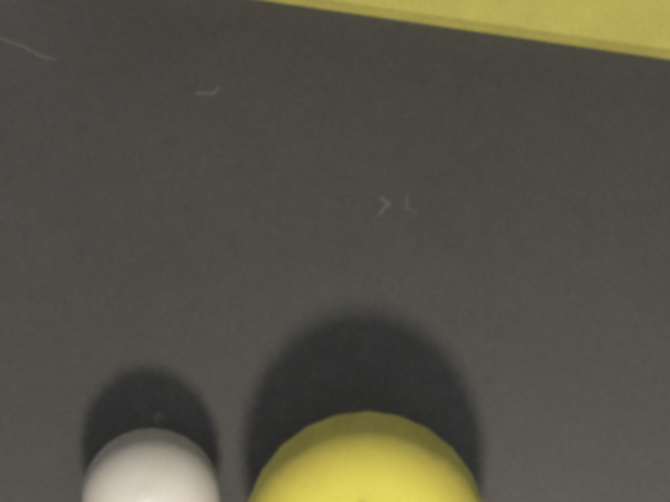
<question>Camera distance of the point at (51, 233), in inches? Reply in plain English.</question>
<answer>The range from the camera to the point at (51, 233) is 29.8 inches.</answer>
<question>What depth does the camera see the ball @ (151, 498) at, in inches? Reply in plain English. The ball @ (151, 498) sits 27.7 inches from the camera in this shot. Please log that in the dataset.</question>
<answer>The ball @ (151, 498) sits 27.7 inches from the camera.</answer>
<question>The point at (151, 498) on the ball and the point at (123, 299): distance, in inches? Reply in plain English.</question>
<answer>The distance from the point at (151, 498) on the ball to the point at (123, 299) is 3.1 inches.</answer>
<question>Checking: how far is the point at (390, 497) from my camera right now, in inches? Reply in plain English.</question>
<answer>The distance between the lens and the point at (390, 497) is 26.7 inches.</answer>
